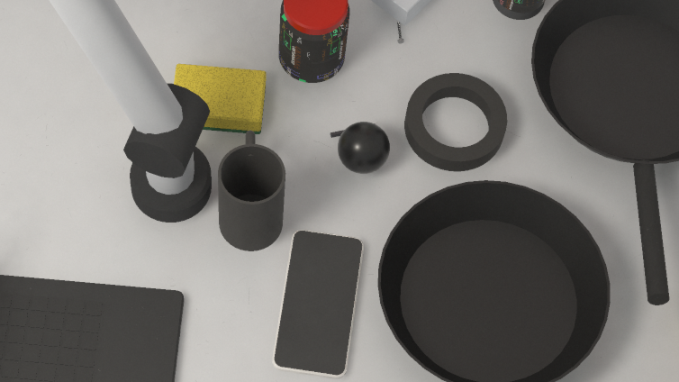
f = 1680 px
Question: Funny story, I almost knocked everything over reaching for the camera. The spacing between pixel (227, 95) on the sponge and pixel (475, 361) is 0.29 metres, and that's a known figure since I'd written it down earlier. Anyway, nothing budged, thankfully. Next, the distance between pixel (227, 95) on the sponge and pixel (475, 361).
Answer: 0.29 metres

